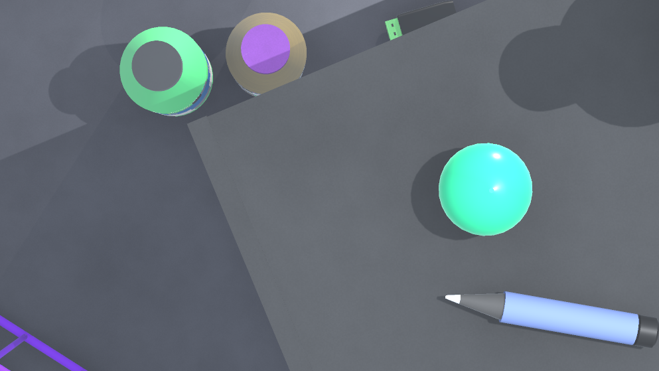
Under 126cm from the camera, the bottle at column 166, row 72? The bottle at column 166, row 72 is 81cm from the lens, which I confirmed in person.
Yes.
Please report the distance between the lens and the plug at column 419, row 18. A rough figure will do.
Roughly 94cm.
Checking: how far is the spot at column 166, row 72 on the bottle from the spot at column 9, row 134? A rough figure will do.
Roughly 17cm.
